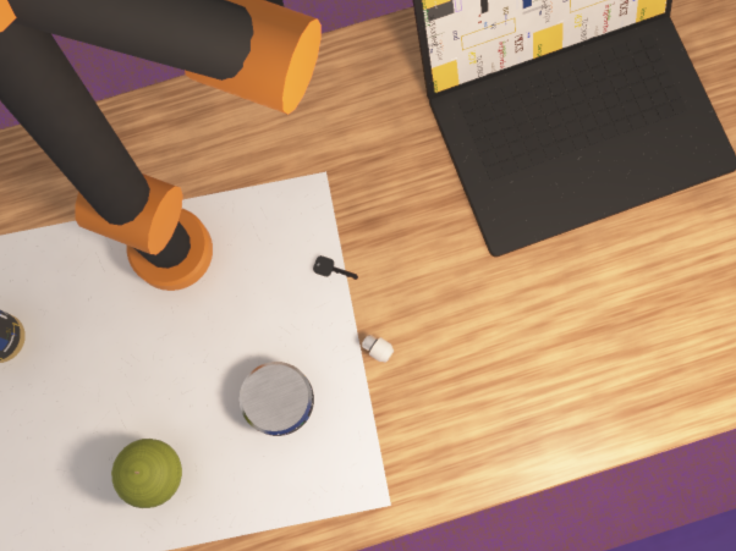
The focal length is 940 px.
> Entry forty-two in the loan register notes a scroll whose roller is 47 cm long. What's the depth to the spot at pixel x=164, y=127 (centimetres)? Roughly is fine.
~120 cm
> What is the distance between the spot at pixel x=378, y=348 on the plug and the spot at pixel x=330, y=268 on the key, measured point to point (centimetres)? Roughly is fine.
~12 cm
